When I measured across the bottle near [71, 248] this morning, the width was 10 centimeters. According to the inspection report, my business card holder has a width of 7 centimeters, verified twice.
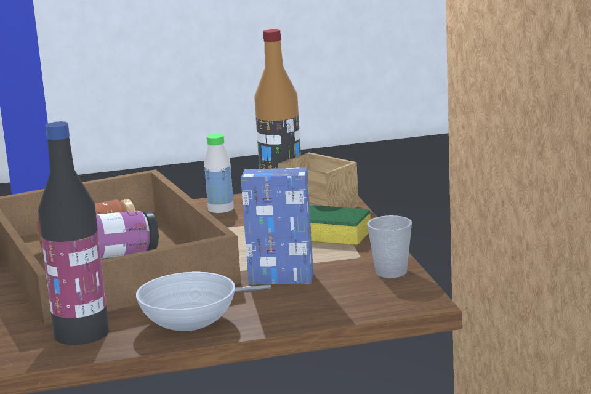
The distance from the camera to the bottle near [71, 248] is 233 centimeters.
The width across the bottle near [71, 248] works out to 10 centimeters.
